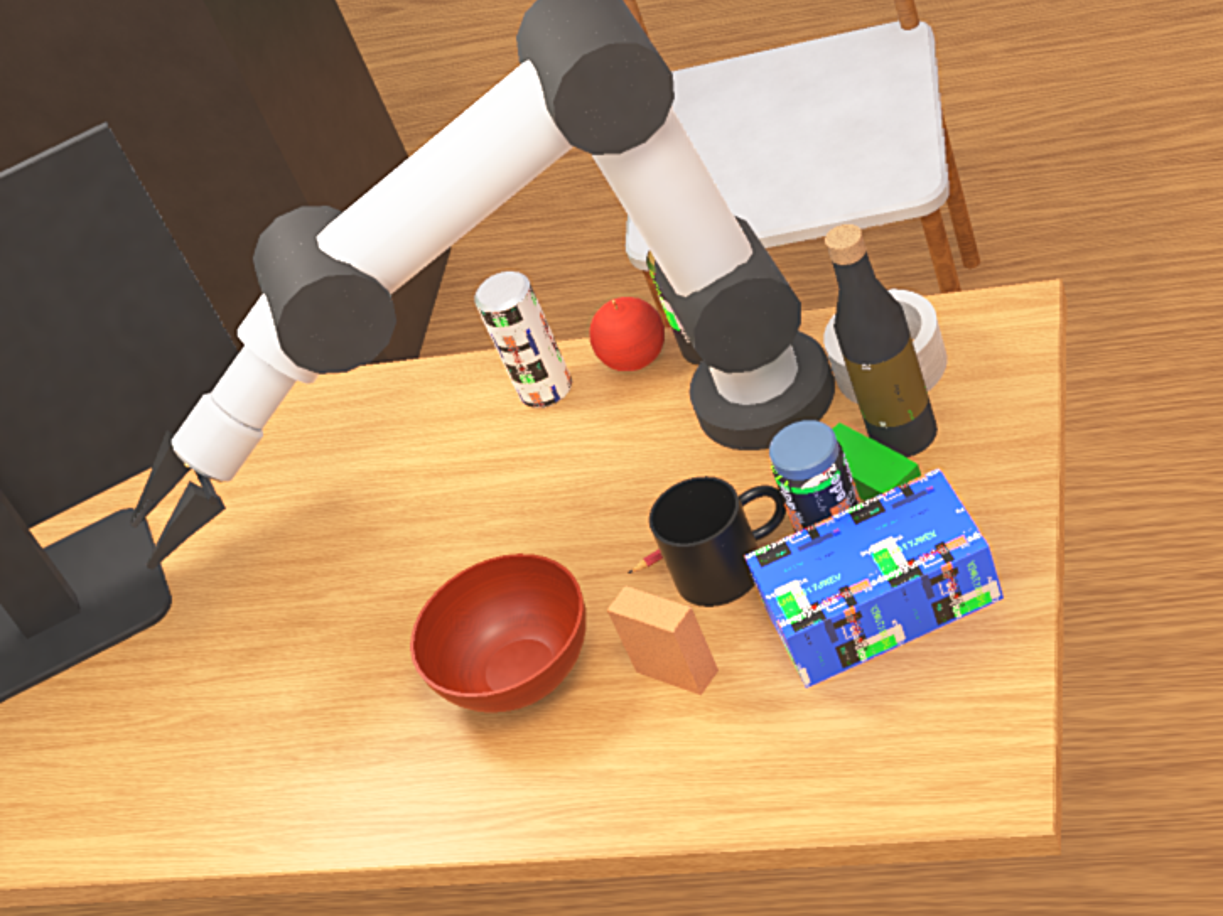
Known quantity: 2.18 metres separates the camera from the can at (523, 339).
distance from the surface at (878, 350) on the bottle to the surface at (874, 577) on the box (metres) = 0.22
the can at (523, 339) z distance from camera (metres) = 2.18
